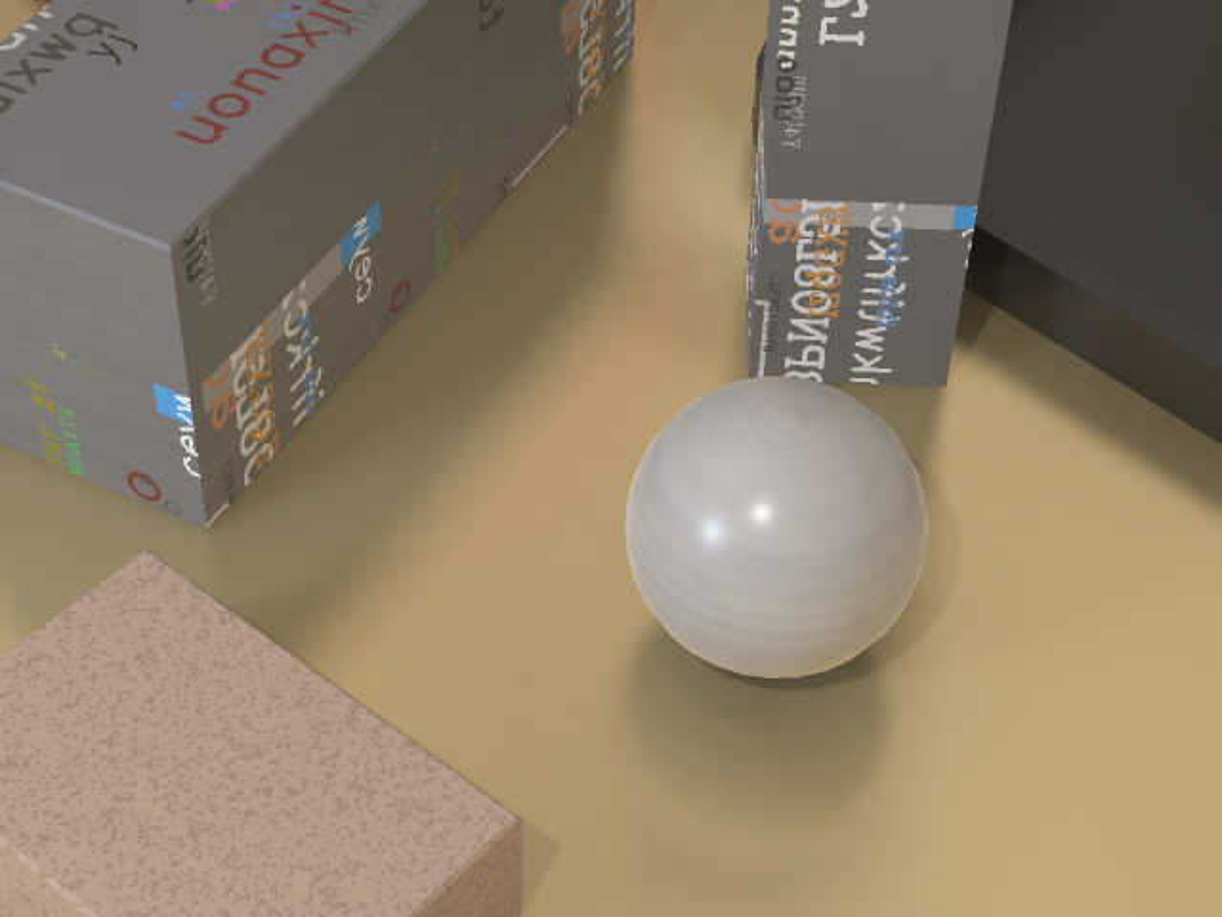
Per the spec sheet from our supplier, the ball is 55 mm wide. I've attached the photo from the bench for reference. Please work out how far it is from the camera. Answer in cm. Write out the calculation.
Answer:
Actual size ≈ 5.5 cm, as given
Endpoints: (627, 527), (927, 527)
Size in the image = 927 - 627 = 300 px
Focal length ≈ 2420 px
Distance from the camera = focal length × actual size / size in the image = 2420 × 5.5 / 300 = 44.4 cm
